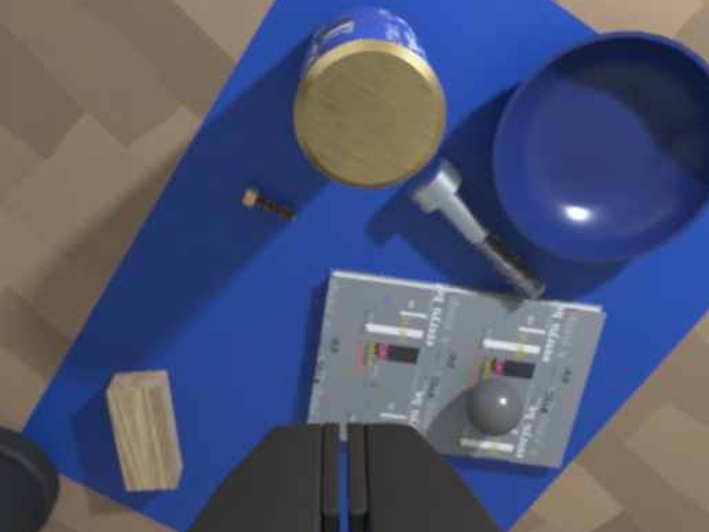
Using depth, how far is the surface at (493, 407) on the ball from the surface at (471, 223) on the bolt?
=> about 113 mm
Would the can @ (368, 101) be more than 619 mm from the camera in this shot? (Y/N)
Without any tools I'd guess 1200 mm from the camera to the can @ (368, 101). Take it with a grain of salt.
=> N
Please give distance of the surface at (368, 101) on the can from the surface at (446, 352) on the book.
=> about 222 mm
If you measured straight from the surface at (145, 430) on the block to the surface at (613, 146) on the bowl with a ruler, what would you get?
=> about 337 mm
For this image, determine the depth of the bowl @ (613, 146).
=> about 488 mm
